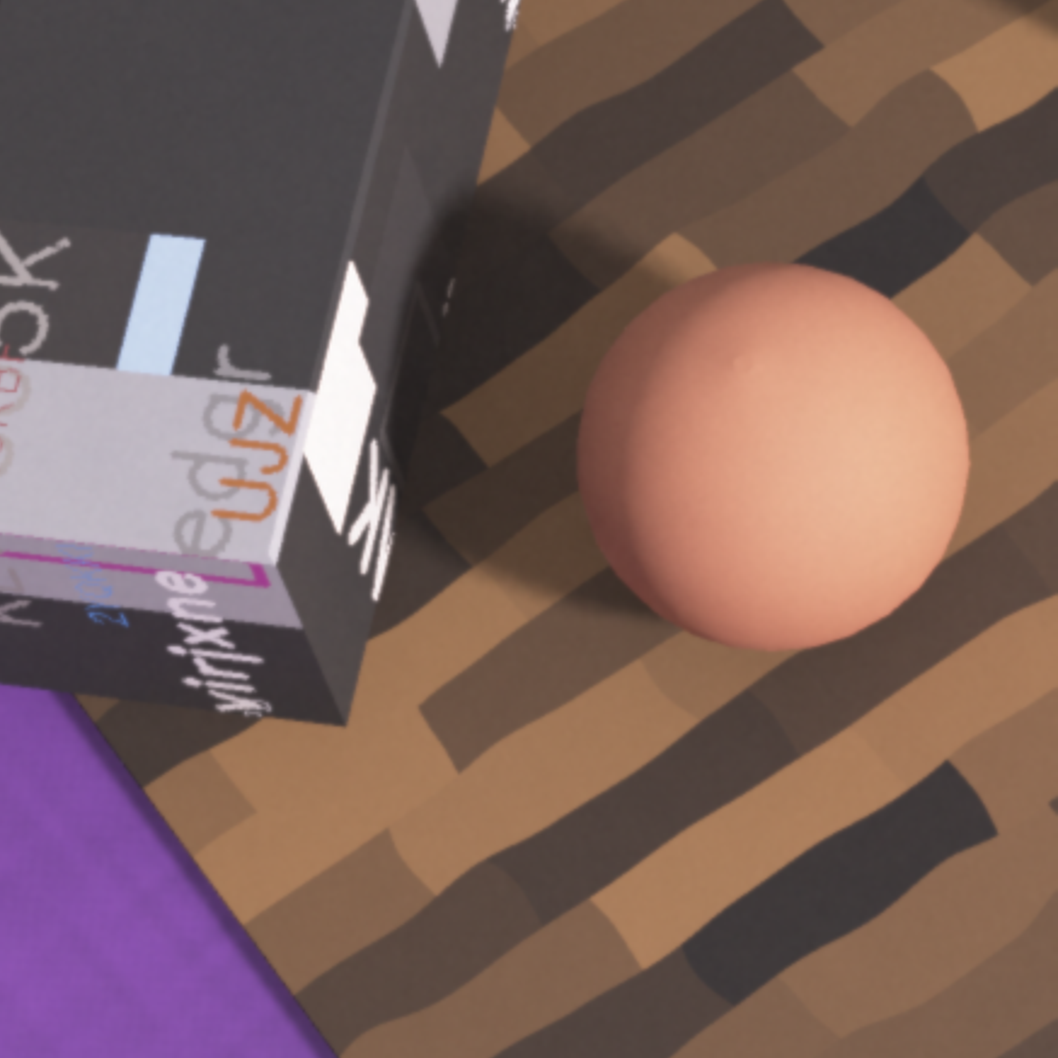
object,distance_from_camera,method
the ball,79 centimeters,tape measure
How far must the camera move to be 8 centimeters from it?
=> 71 centimeters
